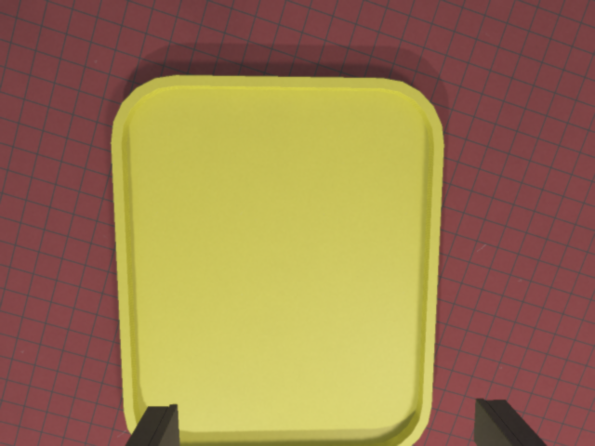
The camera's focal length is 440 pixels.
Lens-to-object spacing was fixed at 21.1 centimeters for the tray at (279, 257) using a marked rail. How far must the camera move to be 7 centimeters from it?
That would be 14.1 centimeters.
